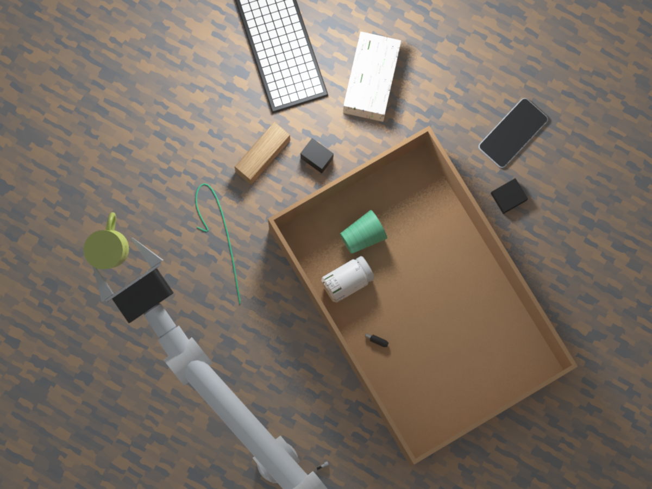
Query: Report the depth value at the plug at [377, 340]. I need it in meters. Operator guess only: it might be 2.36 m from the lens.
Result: 3.54 m
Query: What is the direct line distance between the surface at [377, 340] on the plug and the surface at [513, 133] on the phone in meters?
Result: 0.55 m
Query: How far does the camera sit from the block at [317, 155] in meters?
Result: 3.57 m
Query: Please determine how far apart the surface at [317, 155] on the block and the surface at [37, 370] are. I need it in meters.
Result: 0.76 m
